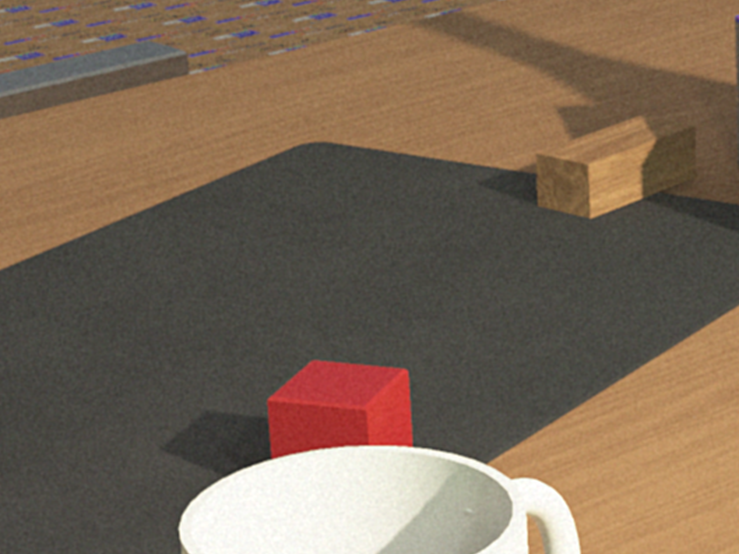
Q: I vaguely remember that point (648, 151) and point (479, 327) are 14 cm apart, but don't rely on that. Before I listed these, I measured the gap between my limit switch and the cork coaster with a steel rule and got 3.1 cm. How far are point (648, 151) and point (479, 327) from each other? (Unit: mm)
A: 184 mm
